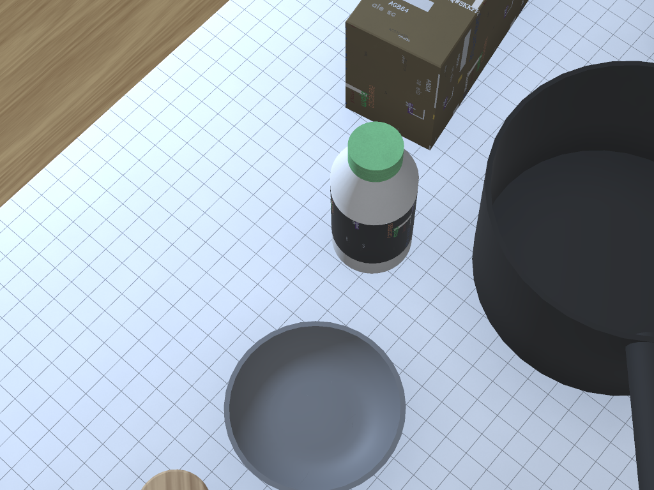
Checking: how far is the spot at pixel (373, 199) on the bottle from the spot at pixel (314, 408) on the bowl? Roughly 0.13 m
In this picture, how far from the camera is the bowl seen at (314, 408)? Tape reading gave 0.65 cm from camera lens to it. 0.65 cm can't be right. It looks like about 0.65 m.
